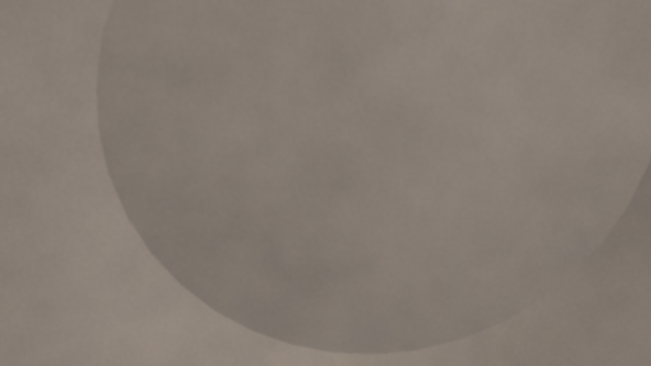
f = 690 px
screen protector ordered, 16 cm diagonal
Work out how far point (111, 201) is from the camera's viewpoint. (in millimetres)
It's roughly 182 mm from the lens.
